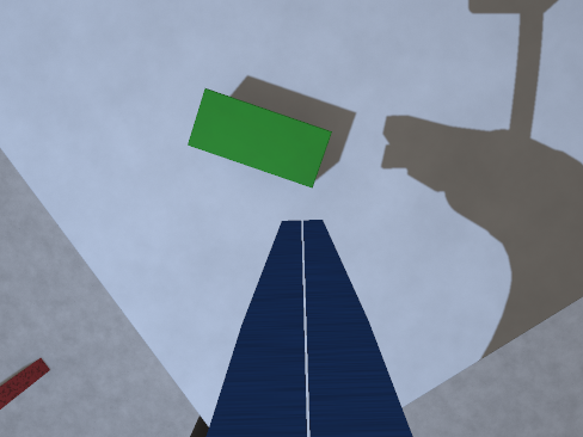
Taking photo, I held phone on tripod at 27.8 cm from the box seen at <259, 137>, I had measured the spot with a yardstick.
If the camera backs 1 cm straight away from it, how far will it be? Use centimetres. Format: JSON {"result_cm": 28.8}
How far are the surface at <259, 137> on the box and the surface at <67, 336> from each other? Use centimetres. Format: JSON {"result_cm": 147.4}
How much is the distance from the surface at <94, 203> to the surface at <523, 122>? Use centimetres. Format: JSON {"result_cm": 41.9}
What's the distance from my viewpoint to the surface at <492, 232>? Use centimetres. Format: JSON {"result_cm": 34.3}
